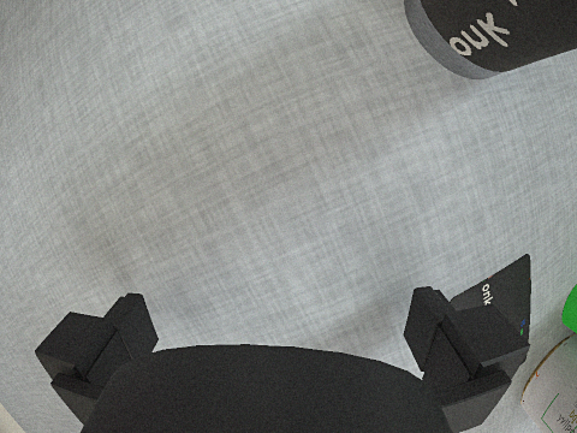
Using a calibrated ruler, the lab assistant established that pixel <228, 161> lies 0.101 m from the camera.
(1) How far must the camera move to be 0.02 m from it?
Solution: That comes to 0.081 m.
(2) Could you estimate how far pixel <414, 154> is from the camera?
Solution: The camera is 0.099 m from pixel <414, 154>.
